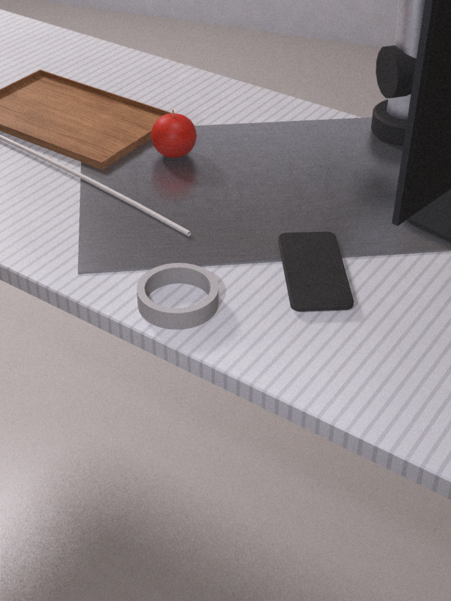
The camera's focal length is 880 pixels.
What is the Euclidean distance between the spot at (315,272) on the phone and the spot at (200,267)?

138 millimeters.

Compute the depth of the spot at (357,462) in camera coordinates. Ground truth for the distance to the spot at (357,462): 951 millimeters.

951 millimeters.

